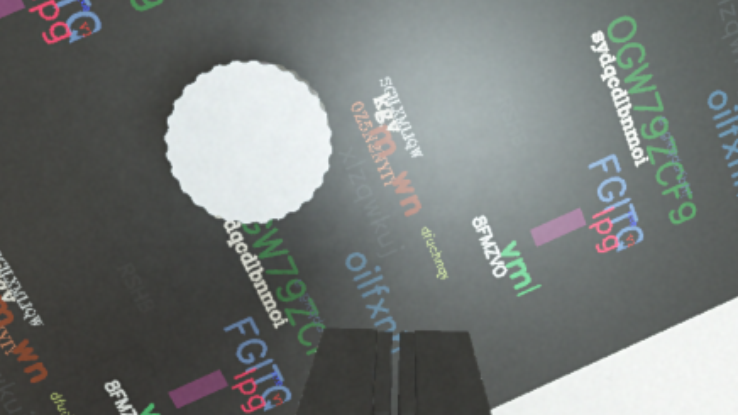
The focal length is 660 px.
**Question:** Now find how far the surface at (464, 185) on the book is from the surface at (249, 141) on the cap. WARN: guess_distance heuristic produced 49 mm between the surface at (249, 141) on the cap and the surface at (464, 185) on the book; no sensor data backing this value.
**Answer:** 57 mm.

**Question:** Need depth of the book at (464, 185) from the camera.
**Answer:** 155 mm.

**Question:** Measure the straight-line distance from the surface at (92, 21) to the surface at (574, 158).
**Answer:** 112 mm.

